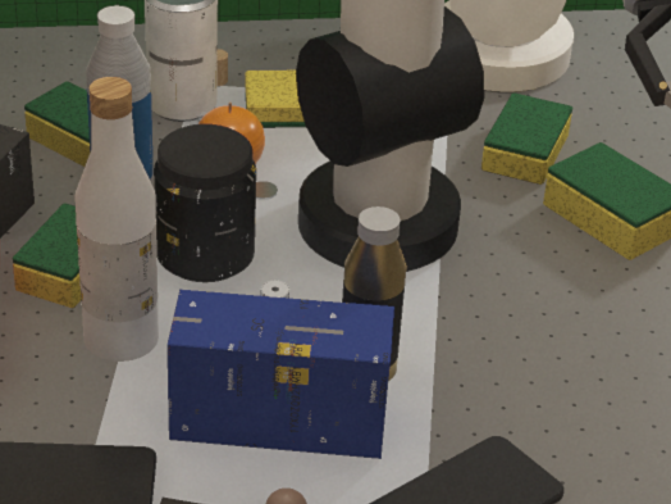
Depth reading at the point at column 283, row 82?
1.615 meters.

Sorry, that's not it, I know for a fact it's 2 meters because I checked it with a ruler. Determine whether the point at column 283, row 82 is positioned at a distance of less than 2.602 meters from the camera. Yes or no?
Yes.

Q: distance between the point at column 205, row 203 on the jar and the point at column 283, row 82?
0.364 meters.

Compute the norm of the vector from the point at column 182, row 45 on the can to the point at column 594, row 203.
0.489 meters.

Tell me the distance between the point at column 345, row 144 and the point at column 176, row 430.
0.342 meters.

